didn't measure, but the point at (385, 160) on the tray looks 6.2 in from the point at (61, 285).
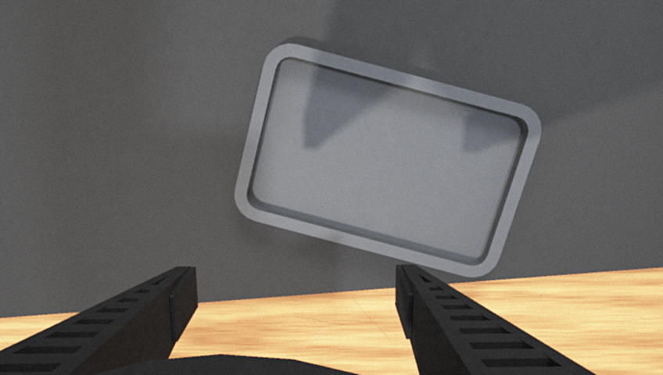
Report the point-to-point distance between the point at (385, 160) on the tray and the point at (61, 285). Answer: Roughly 7.8 in
